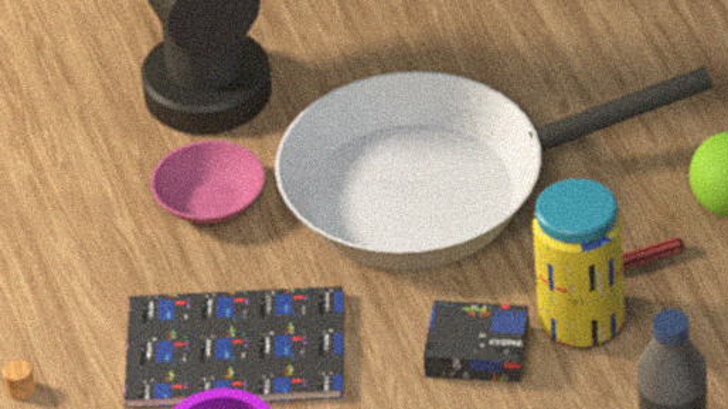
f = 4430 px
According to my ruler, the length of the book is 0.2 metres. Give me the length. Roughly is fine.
0.2 metres
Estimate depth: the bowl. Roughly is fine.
about 4.3 metres
